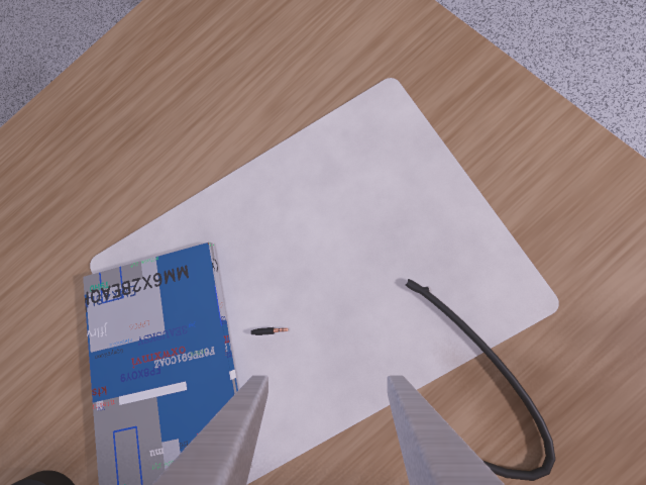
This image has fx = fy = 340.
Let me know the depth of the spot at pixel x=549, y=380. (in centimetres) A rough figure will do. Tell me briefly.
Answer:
The camera is 29 centimeters from the spot at pixel x=549, y=380.
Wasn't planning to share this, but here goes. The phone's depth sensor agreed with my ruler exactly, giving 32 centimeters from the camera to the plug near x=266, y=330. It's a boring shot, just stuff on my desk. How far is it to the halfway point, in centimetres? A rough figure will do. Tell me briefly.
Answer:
That would be 16 centimeters.
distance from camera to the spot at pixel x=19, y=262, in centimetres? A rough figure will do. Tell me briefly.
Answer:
39 centimeters.
